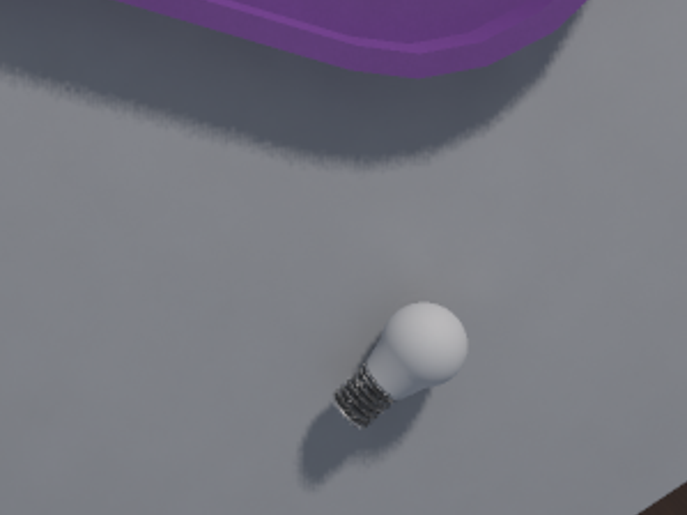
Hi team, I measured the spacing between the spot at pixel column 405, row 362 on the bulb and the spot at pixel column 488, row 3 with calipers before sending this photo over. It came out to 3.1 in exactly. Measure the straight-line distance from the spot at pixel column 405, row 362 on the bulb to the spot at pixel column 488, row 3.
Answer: 3.1 in
